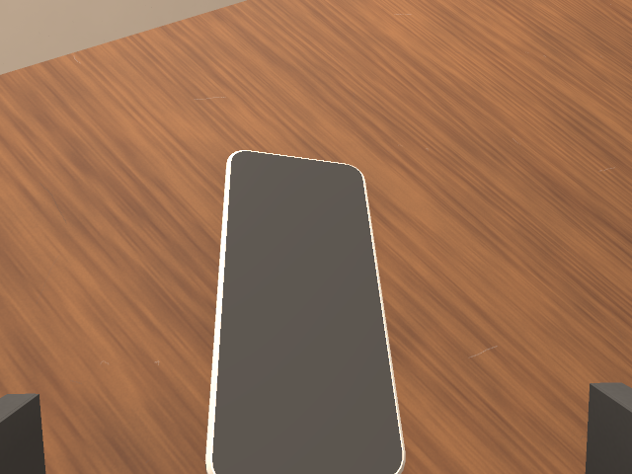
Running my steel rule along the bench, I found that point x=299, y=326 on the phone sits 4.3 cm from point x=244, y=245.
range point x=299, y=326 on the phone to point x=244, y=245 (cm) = 4.3
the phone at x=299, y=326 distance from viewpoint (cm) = 17.5
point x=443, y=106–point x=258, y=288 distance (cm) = 19.6
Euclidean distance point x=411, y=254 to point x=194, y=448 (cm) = 13.2
